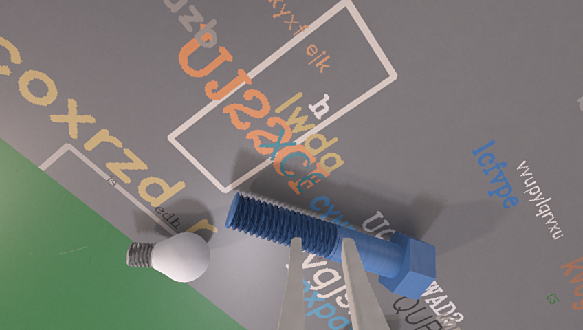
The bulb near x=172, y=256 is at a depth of 20.1 cm.
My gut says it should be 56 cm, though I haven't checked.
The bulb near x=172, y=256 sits 20.1 cm from the camera.
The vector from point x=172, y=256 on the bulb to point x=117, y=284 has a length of 7.2 cm.
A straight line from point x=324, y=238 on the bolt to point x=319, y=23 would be 10.6 cm long.
